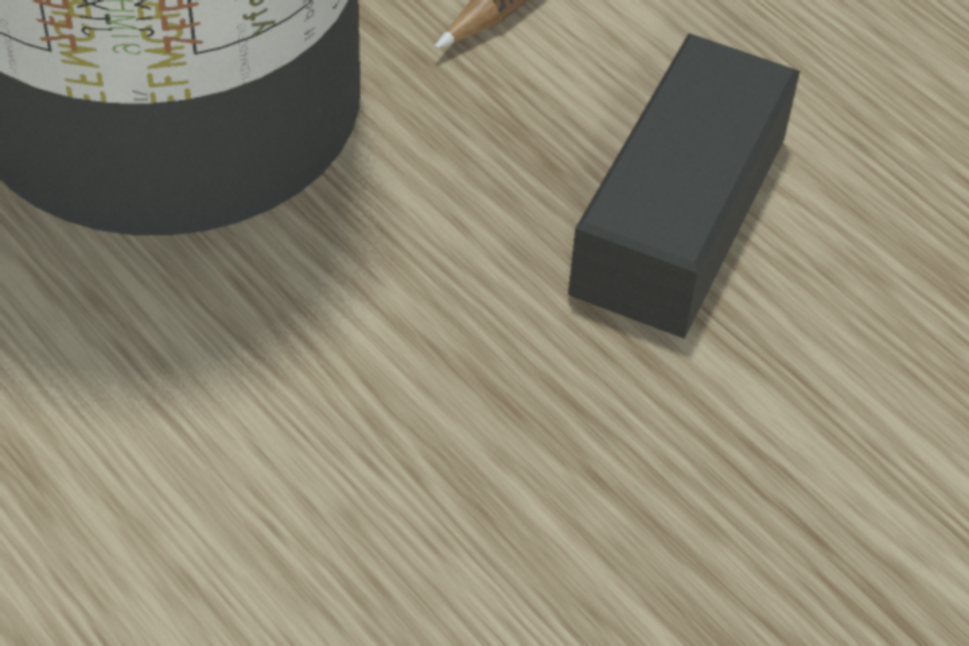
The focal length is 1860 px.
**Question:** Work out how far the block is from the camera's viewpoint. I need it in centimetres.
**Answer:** 38.6 cm

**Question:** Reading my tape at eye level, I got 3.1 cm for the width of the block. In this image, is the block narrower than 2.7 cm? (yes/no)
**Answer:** no

